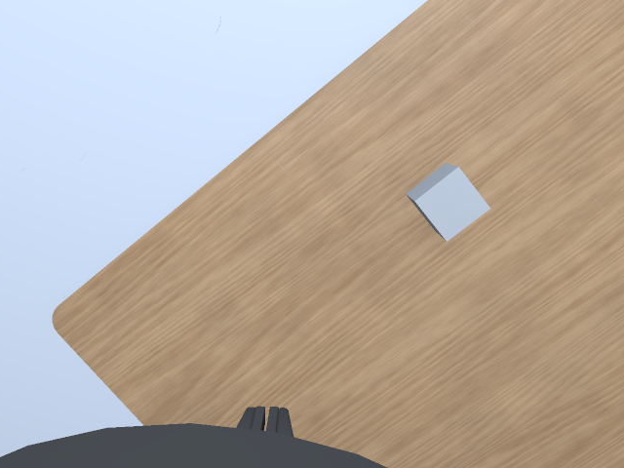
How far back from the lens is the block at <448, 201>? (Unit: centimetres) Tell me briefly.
The camera sees the block at <448, 201> at a depth of 37 centimeters.
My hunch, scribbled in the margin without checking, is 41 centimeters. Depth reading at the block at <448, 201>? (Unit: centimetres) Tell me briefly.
The distance between the lens and the block at <448, 201> is 37 centimeters.
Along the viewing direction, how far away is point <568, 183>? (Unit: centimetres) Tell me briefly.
In camera coordinates, point <568, 183> has a depth of 41 centimeters.
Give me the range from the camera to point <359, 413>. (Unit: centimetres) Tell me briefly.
Point <359, 413> sits 45 centimeters from the camera.
